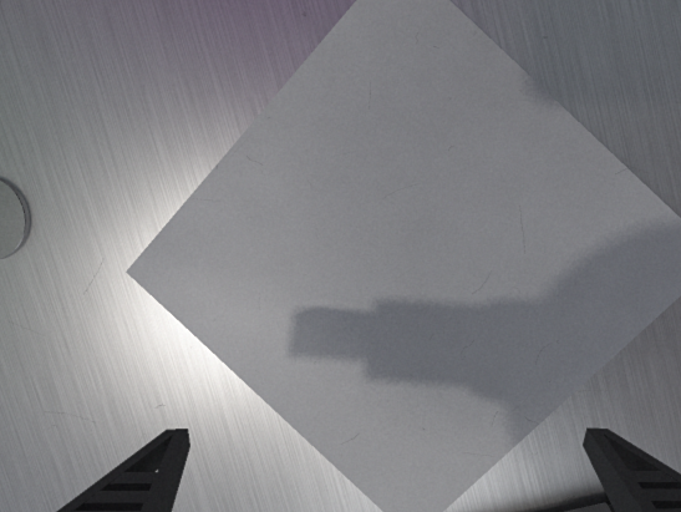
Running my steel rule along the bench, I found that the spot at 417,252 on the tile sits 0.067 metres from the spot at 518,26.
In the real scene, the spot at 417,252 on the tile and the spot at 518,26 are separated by 0.067 metres, point to point.
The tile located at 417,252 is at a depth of 0.158 metres.
